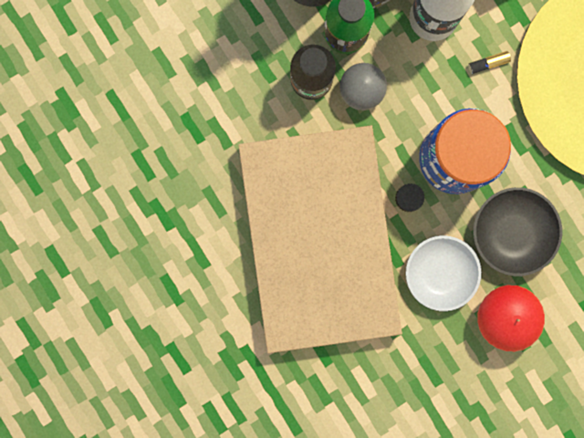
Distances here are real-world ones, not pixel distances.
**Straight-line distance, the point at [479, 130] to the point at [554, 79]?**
Approximately 0.19 m

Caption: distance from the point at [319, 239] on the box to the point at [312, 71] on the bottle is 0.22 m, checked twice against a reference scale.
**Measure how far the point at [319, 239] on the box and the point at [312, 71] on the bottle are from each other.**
0.22 m

